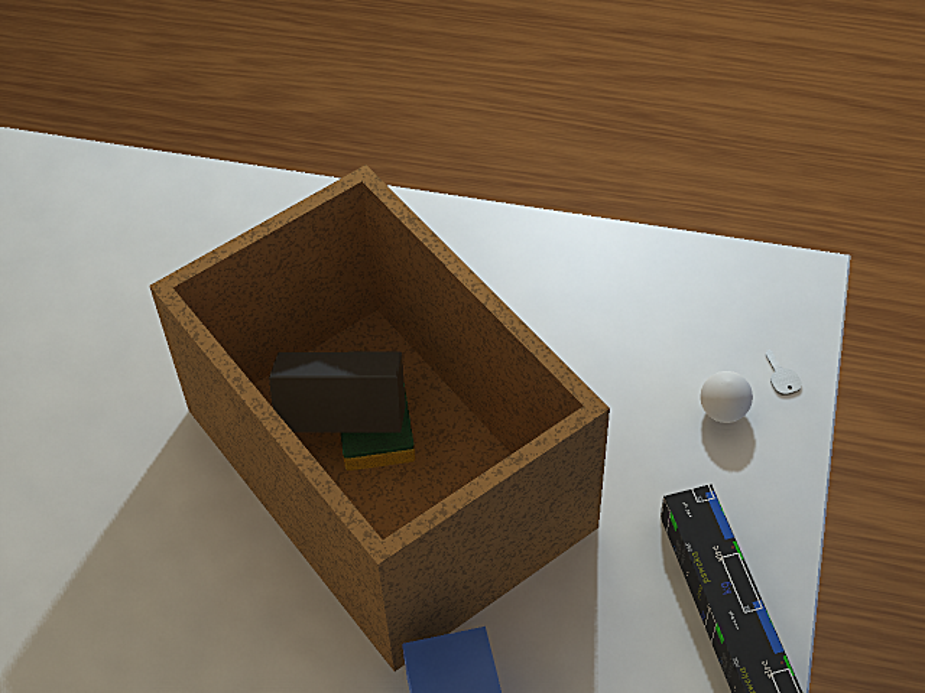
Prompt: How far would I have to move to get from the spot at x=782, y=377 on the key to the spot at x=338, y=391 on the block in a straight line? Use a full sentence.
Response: Measured in 3D, the distance from the spot at x=782, y=377 on the key to the spot at x=338, y=391 on the block is 37.9 centimetres.

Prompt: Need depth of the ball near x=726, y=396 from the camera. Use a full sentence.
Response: The depth of the ball near x=726, y=396 is 120.5 centimetres.

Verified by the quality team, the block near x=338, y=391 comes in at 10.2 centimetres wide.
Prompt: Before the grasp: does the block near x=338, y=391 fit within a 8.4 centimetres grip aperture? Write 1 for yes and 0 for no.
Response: 0

